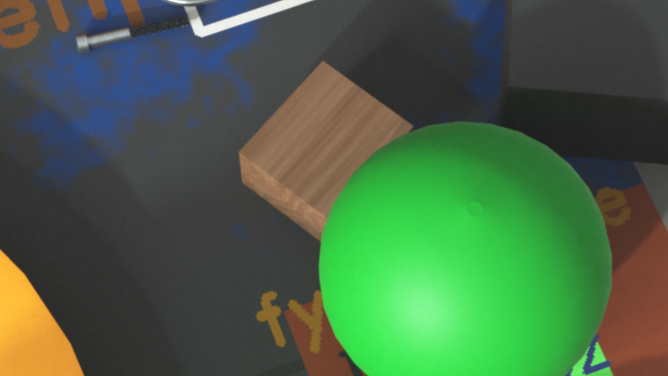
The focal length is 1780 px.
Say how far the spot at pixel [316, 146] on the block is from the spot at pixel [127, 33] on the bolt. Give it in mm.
It's about 55 mm.
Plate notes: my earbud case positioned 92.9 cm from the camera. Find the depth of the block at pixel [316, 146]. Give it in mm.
The block at pixel [316, 146] sits about 373 mm away.
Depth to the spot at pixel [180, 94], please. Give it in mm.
It's roughly 395 mm from the lens.
